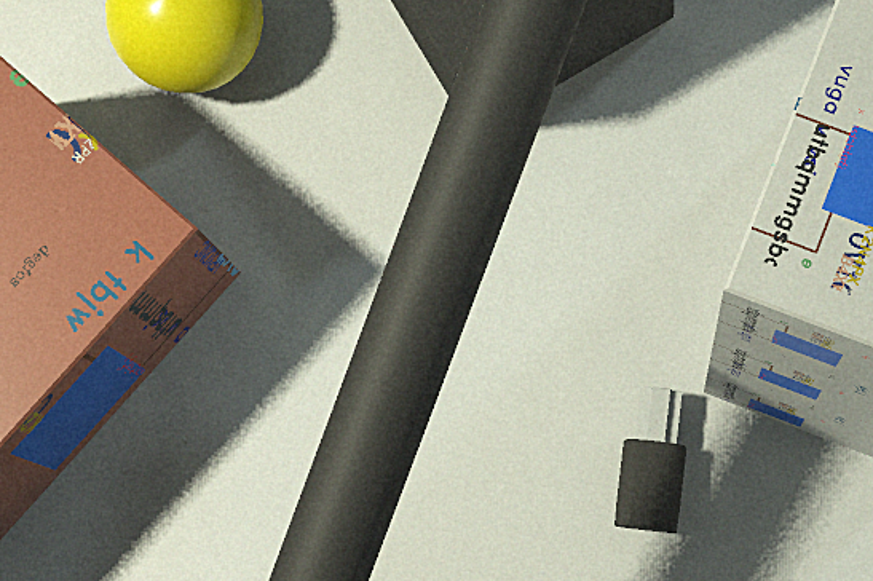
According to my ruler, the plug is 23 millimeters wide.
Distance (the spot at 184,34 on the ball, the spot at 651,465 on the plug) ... 236 millimeters
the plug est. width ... 23 millimeters
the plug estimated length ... 54 millimeters
